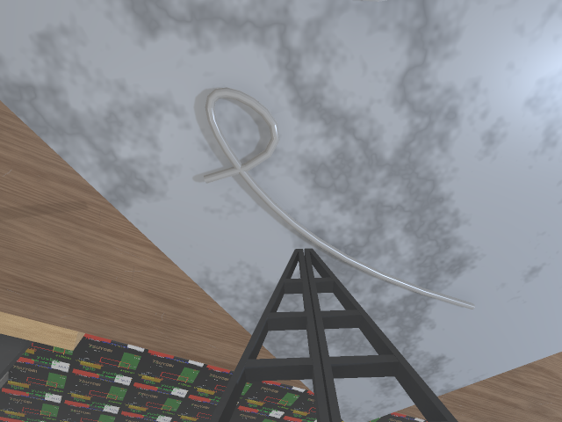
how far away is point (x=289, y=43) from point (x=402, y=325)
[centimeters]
Roughly 28.4 cm in a straight line.
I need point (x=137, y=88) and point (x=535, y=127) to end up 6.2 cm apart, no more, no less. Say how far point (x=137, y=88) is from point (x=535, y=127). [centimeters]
Around 27.7 cm, point to point.
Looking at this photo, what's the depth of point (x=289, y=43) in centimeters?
It's roughly 16 cm from the lens.
